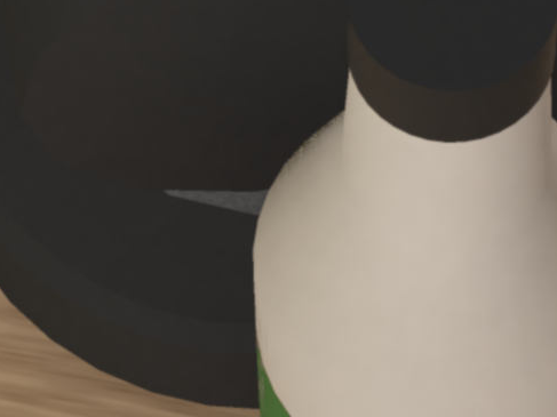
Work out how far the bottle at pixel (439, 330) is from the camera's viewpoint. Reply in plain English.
73.4 centimeters from the camera.

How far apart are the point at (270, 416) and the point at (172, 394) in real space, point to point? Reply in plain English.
It's about 10.4 centimeters.

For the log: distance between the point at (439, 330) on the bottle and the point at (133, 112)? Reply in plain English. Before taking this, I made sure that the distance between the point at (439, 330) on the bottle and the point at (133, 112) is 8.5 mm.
I think there's been a mix-up: it looks like 8.5 centimeters, not 8.5 mm.

